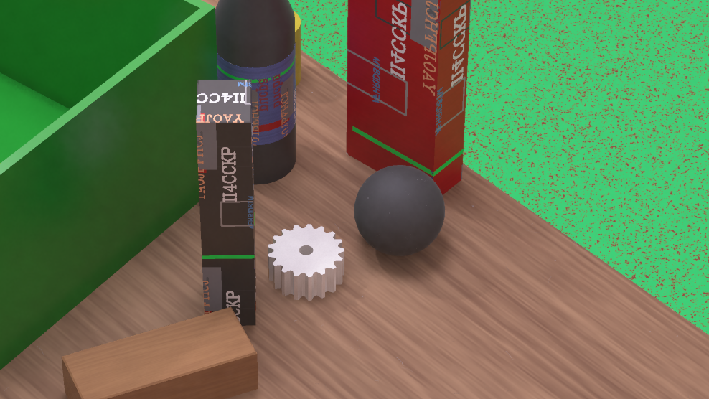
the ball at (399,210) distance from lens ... 1.9 m
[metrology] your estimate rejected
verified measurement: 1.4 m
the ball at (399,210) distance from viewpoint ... 1.4 m
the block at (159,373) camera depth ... 1.3 m
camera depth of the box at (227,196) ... 1.3 m
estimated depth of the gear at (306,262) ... 1.4 m
